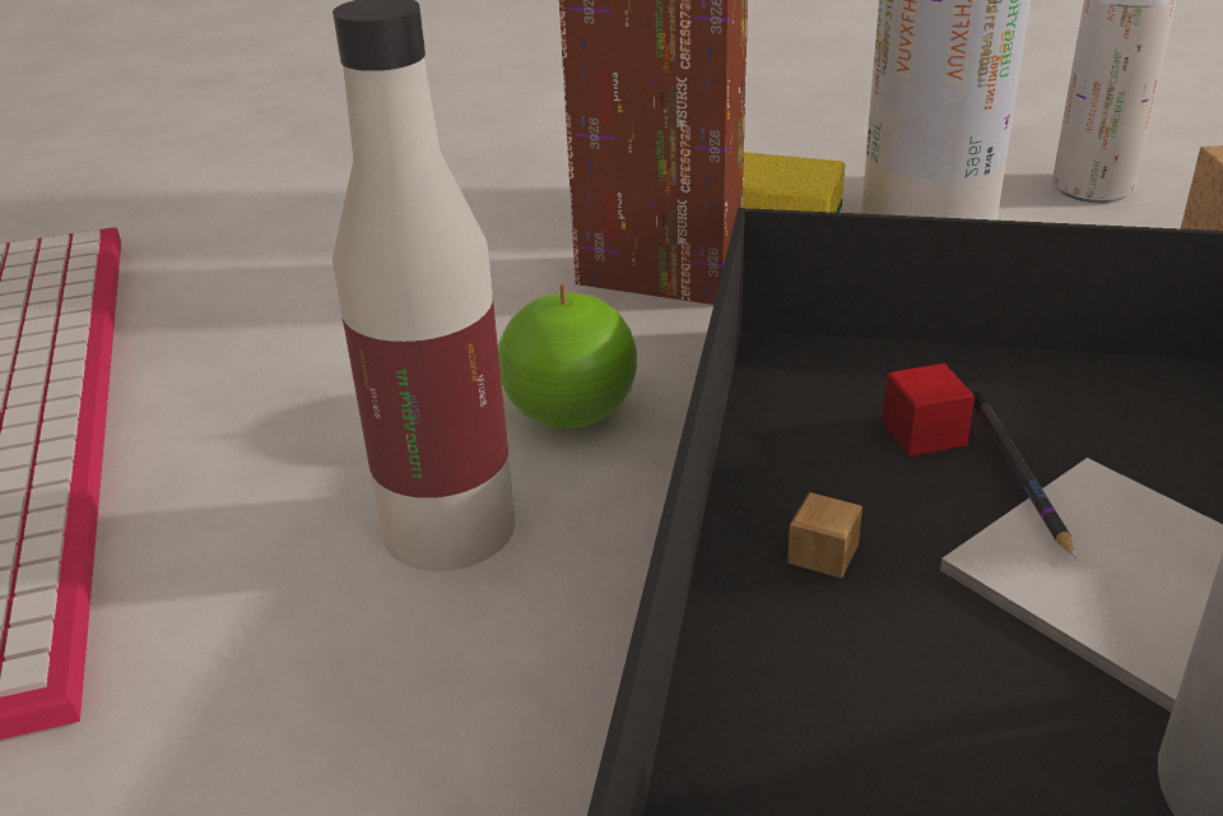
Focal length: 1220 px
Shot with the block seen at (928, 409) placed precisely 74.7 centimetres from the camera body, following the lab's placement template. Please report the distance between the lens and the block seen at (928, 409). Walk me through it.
Depth = 74.7 cm (your figure)
There's nothing to calculate: the depth is 74.7 cm.
